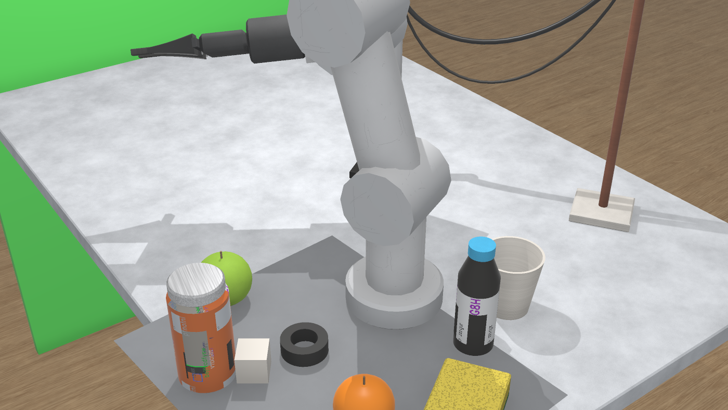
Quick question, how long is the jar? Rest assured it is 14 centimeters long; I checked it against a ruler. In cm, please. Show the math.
True size ≈ 14.0 cm (given)
There's nothing to calculate: the length is 14.0 cm.
